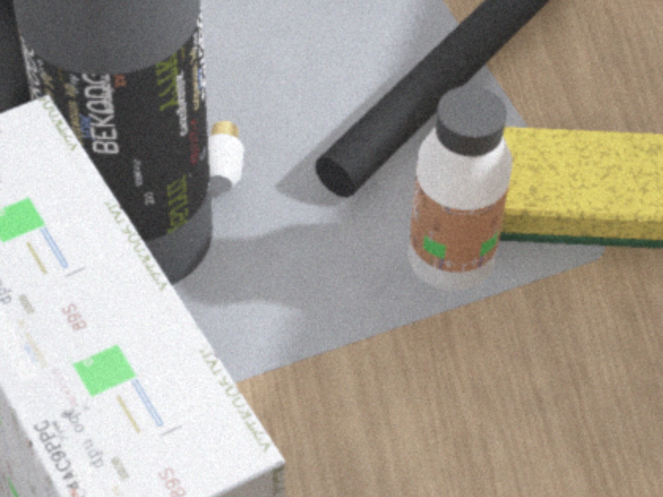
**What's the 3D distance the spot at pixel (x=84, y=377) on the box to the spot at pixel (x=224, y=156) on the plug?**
31.1 cm.

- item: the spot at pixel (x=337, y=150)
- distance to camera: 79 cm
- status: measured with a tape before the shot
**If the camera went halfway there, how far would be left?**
39.5 cm.

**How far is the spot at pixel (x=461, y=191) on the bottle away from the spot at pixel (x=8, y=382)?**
28.8 cm.

